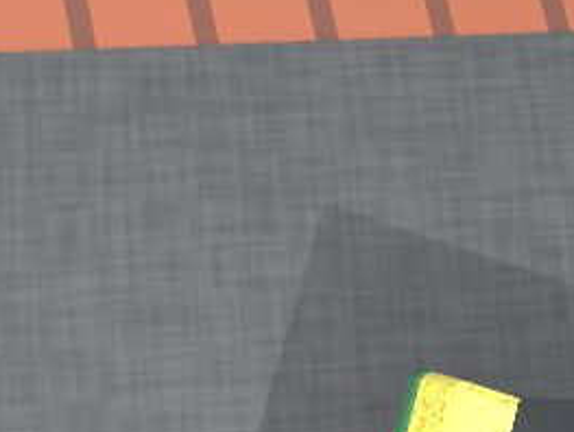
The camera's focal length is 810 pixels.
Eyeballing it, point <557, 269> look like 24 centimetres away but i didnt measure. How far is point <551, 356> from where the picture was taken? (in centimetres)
about 21 centimetres

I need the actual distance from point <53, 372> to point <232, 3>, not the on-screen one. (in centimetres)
about 9.9 centimetres

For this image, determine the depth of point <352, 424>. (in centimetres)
about 19.8 centimetres

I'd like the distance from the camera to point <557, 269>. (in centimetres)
about 21.2 centimetres

